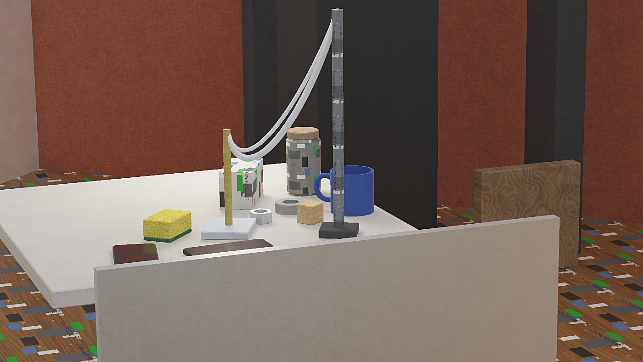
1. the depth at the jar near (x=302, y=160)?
~3.14 m.
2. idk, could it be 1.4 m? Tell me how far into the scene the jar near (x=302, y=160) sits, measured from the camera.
~3.14 m.
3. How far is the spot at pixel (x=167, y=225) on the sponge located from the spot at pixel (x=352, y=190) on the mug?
~0.38 m.
